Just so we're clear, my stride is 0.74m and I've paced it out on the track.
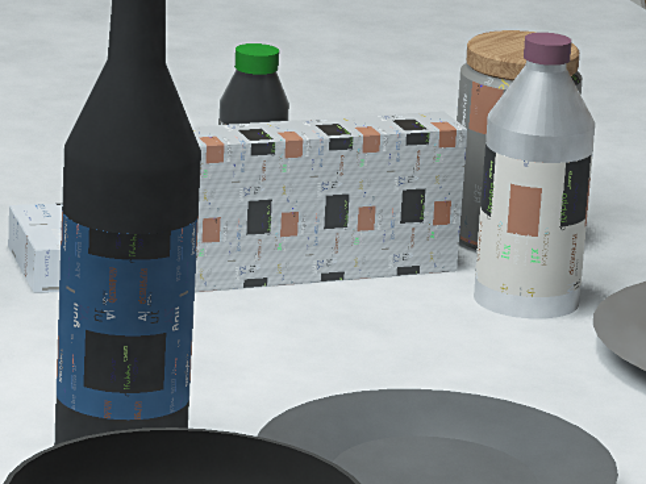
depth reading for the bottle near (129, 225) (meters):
1.82
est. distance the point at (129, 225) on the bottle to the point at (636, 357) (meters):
0.4
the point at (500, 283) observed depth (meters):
2.16
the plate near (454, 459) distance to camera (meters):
1.93
